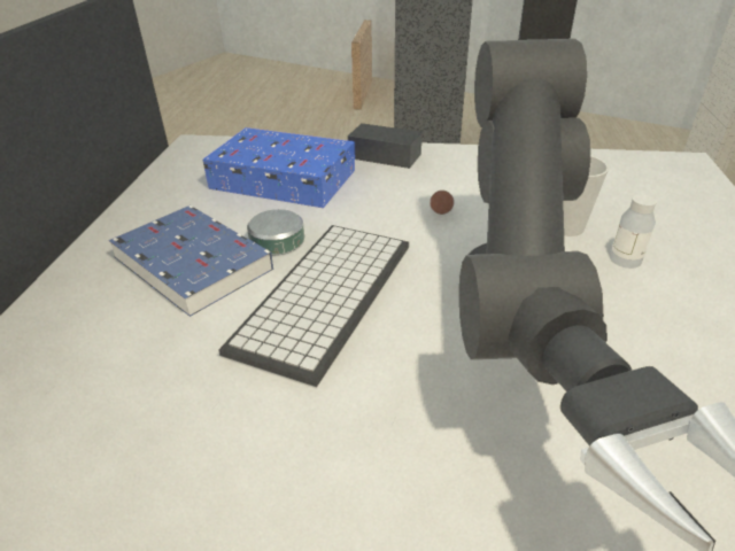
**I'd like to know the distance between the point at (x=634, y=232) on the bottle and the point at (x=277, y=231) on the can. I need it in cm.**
50 cm

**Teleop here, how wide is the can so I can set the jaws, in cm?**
8.2 cm

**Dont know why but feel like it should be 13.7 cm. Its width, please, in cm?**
8.2 cm

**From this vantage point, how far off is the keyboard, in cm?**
70.9 cm

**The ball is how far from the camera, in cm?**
89.2 cm

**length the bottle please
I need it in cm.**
10.4 cm

